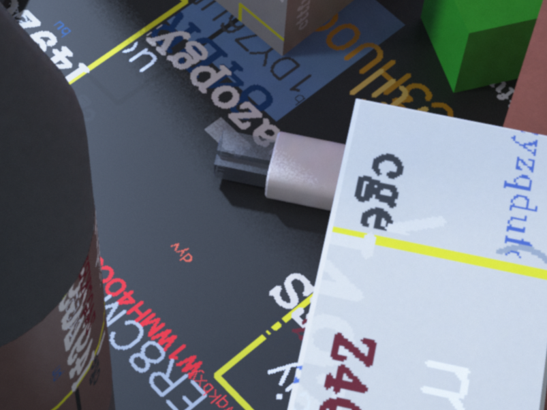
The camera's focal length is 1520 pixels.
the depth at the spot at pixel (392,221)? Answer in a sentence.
Its depth is about 24.2 centimeters.
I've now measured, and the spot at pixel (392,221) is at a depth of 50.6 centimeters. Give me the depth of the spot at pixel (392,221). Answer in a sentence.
It's 50.6 centimeters away.
